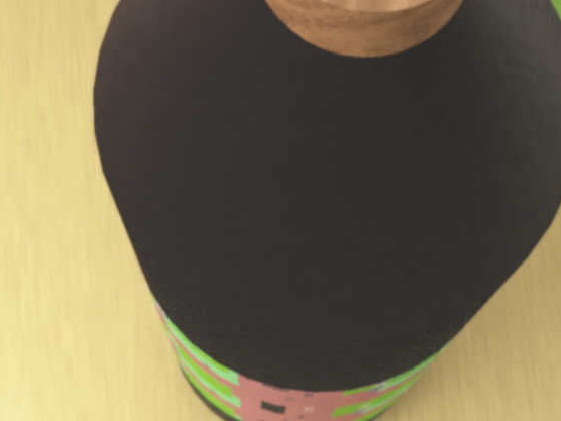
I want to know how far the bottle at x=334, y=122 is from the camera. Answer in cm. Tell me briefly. Maybe 20.1 centimeters.
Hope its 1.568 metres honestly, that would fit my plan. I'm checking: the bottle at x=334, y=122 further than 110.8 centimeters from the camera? No.
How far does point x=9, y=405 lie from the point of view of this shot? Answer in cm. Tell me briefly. It's roughly 46.7 centimeters from the lens.
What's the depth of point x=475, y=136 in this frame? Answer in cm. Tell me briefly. Roughly 21.4 centimeters.
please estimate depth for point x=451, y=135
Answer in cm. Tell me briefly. Close to 20.9 centimeters.
